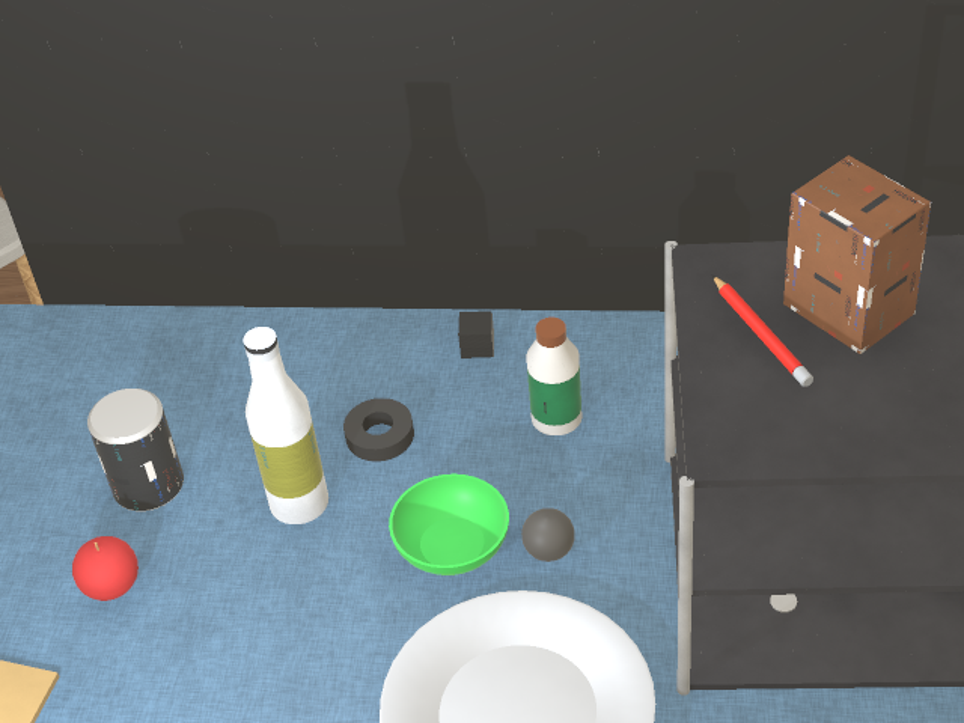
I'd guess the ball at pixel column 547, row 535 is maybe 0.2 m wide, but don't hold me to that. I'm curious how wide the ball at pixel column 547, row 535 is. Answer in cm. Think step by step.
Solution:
Distance from the camera ≈ 157.4 cm
Opposite edges: (521, 534), (574, 534)
Apparent span = 574 - 521 = 53 px
Focal length ≈ 1670 px
Actual span = distance from the camera * apparent span / focal length = 157.4 * 53 / 1670 = 5.0 cm
